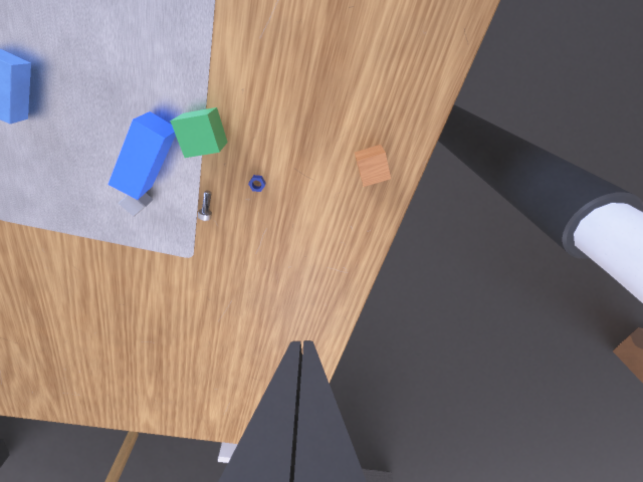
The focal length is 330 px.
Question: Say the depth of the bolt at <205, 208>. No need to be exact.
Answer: Roughly 38 cm.

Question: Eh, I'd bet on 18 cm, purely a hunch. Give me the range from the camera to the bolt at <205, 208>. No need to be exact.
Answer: 38 cm, roughly.

